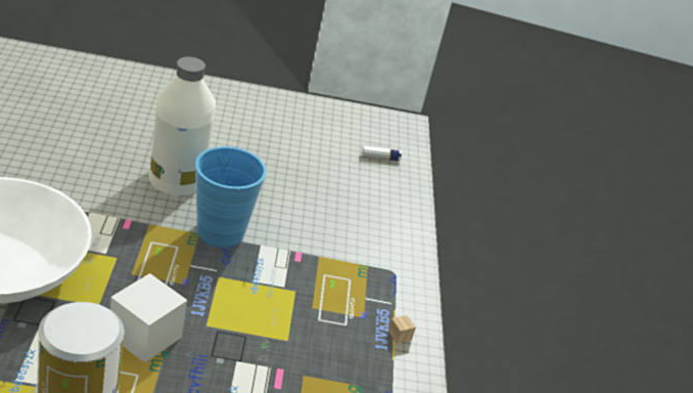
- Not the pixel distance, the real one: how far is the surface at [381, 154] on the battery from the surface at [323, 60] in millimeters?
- Roughly 1682 mm
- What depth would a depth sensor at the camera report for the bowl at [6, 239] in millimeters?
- Roughly 1070 mm
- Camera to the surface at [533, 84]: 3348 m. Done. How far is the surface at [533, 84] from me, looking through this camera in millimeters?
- I think there's been a mix-up: it looks like 3348 mm, not 3348 m.
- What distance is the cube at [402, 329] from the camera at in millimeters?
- Roughly 1057 mm
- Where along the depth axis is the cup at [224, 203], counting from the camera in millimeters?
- Roughly 1086 mm
